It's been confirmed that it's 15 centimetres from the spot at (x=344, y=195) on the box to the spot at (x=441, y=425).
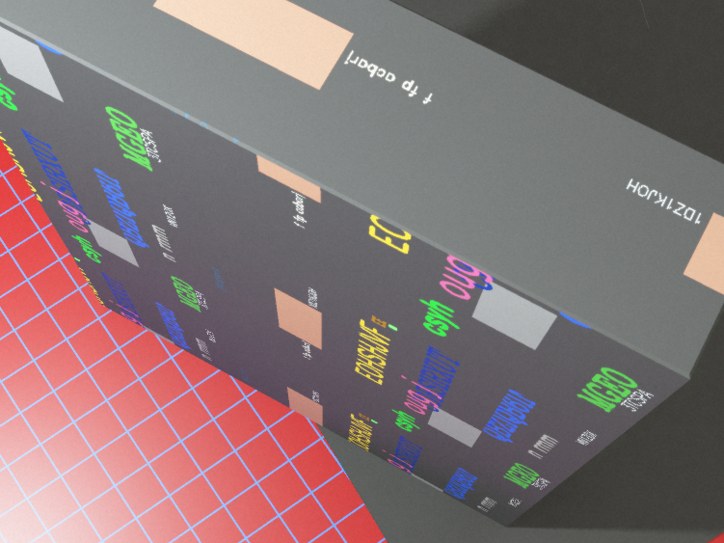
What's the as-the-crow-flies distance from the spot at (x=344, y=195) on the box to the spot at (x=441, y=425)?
15 centimetres

